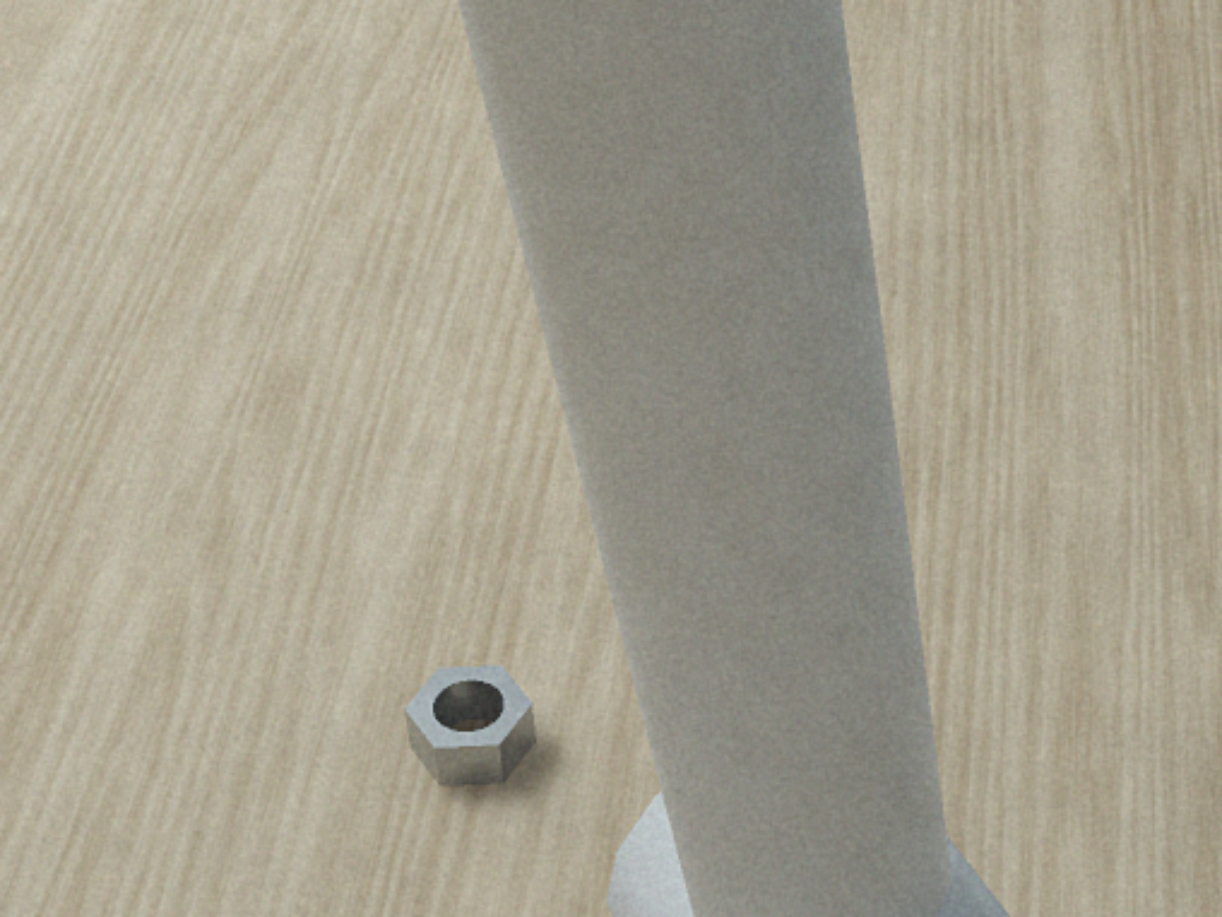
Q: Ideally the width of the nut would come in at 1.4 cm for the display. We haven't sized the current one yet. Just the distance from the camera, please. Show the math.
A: Actual size ≈ 3.6 cm
Endpoints: (408, 728), (533, 722)
Size in pixels = √((533 - 408)² + (728 - 722)²) = 125 px
Focal length ≈ 2570 px
Depth = focal length · actual size / size in pixels = 2570 · 3.6 / 125 = 74.0 cm
